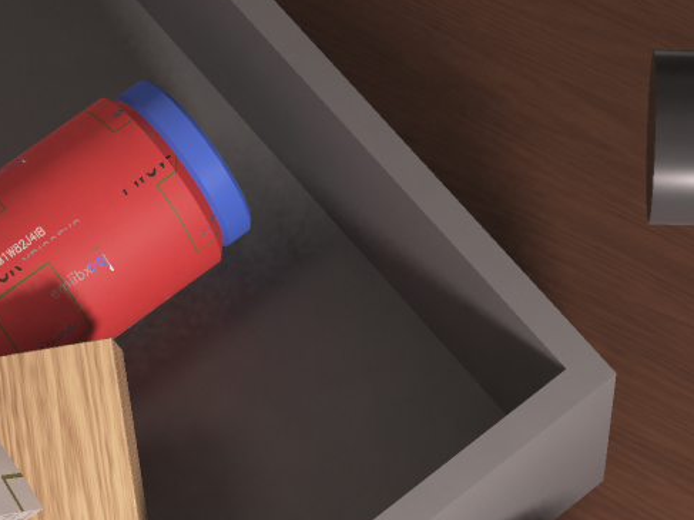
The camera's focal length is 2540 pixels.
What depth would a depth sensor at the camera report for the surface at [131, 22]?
1152 millimetres
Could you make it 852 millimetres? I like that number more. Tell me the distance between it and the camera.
1152 millimetres
